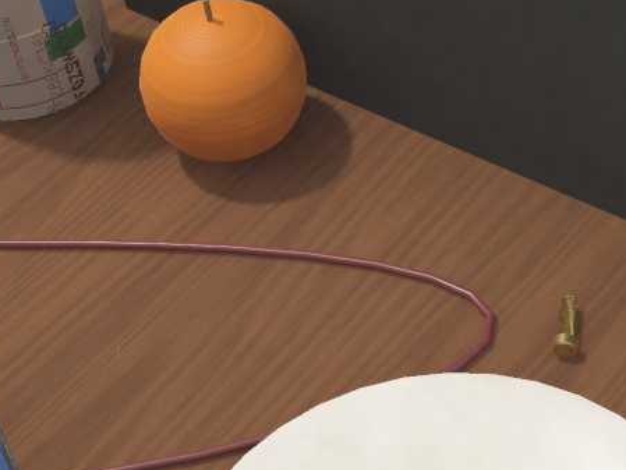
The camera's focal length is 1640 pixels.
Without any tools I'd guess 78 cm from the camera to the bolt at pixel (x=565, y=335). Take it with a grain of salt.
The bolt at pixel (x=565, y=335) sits 58 cm from the camera.
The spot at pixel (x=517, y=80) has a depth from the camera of 61 cm.
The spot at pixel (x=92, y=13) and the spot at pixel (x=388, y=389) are 23 cm apart.
